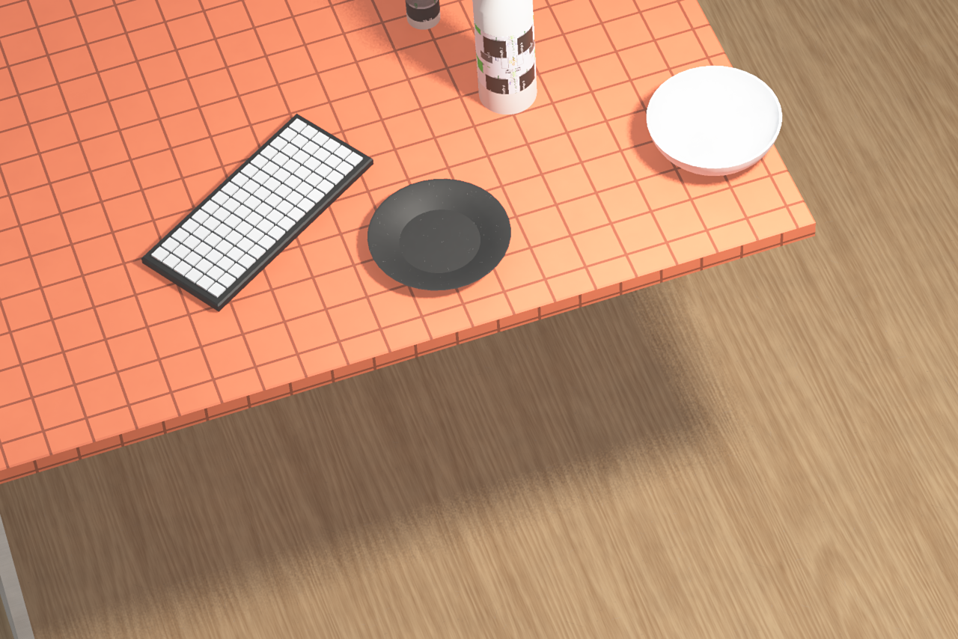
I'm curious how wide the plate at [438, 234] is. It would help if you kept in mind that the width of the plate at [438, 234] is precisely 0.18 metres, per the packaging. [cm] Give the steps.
True span ≈ 18.0 cm (your figure)
So the width is 18.0 cm.
